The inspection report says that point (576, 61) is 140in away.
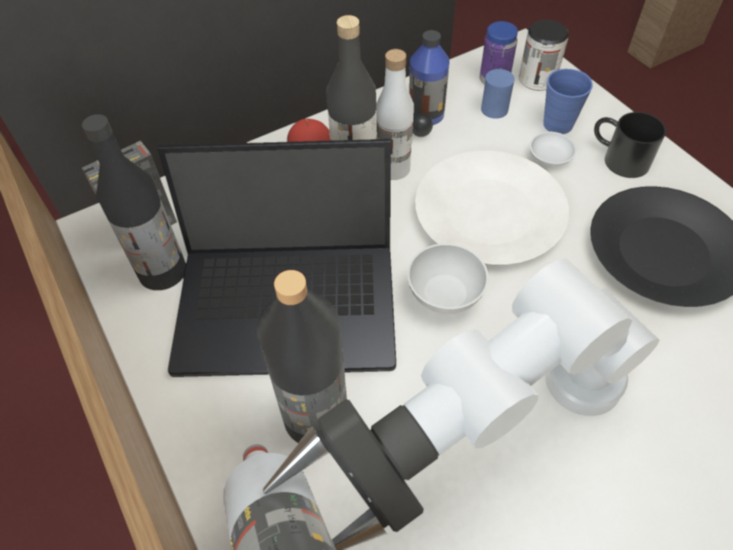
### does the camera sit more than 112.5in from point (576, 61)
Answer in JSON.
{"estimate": true}

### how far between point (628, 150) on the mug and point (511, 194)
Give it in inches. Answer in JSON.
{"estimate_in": 10.9}

